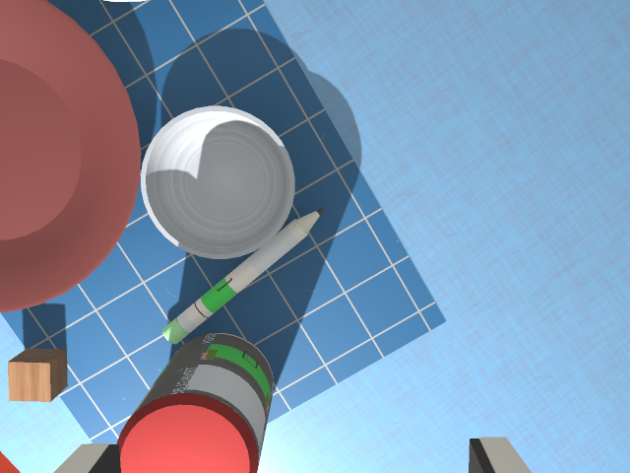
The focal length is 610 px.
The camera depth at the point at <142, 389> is 16.9 inches.
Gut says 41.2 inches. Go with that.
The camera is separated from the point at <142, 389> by 16.9 inches.
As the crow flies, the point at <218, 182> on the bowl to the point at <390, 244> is 4.8 inches.
